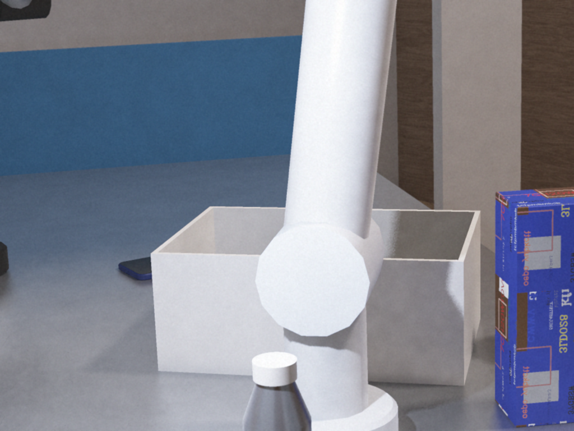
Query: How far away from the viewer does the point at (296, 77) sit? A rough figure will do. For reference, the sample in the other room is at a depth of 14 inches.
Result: ~90 inches.
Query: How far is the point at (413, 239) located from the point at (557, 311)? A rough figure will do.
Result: ~12 inches.
